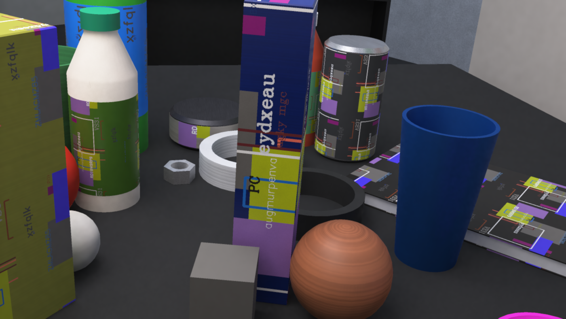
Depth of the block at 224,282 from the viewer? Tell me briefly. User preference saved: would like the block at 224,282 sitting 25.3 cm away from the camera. It's about 36.3 cm away.
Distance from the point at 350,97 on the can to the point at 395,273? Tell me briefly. Estimated: 21.4 cm.
